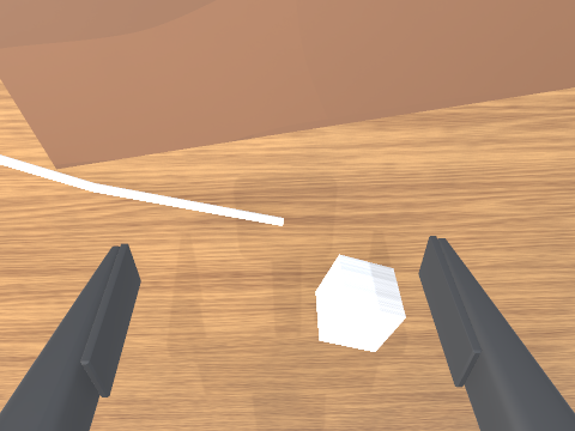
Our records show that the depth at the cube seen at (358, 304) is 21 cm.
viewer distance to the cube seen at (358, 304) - 21 cm.
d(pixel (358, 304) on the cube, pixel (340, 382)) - 13.2 cm.
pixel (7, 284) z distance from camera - 24.4 cm.
